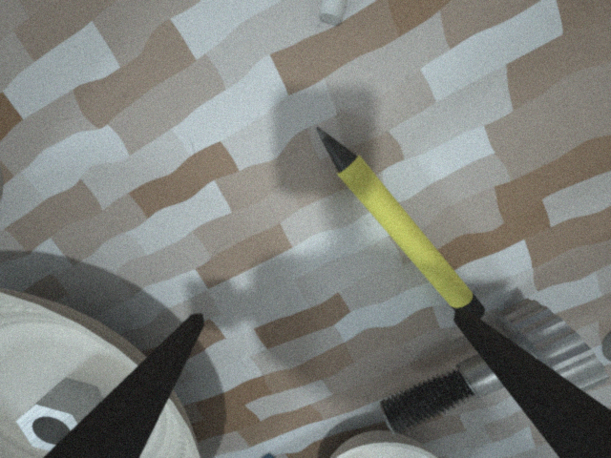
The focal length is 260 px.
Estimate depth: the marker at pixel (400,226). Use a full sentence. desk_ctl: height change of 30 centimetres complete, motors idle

Relative to the camera, the marker at pixel (400,226) sits at a depth of 11 centimetres.

